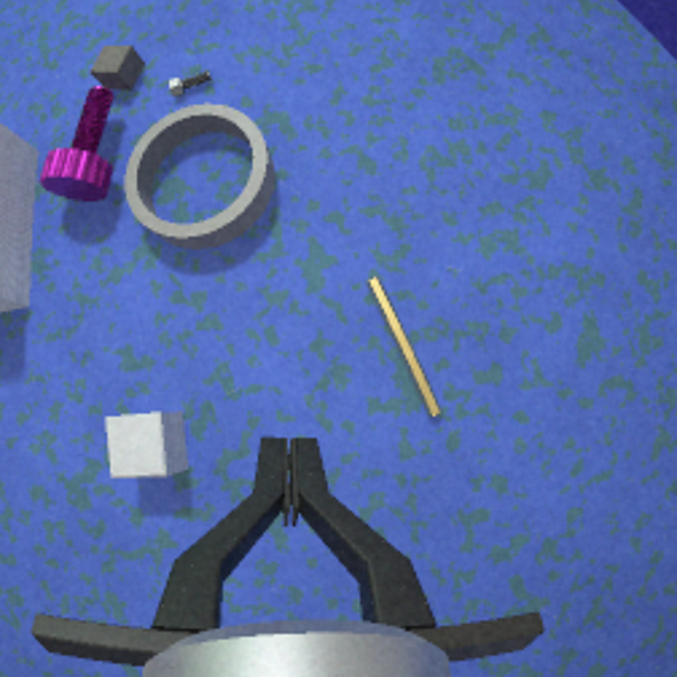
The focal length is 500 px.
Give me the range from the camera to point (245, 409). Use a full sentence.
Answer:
Seen from the camera, point (245, 409) lies at a depth of 28.2 cm.
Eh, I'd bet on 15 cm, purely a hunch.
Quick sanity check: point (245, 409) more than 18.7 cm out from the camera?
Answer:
yes
